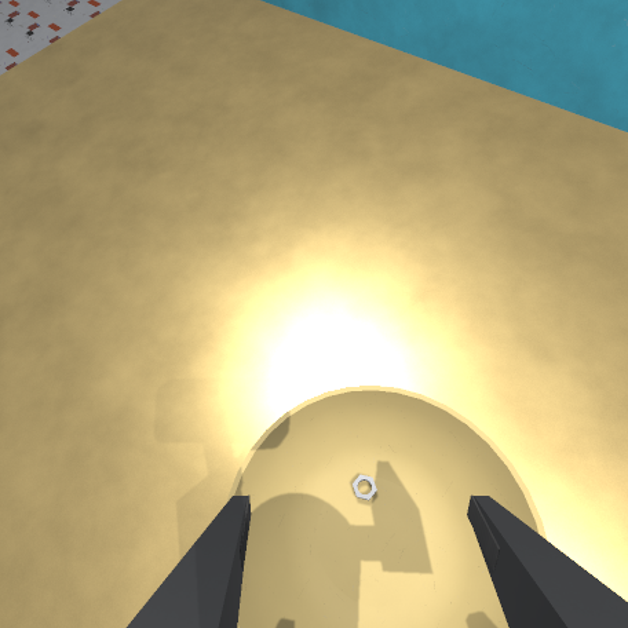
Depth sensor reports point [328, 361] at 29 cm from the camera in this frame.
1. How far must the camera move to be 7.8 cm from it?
21.2 cm
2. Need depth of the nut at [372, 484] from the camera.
23.8 cm
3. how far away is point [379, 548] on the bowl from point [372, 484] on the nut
3.5 cm
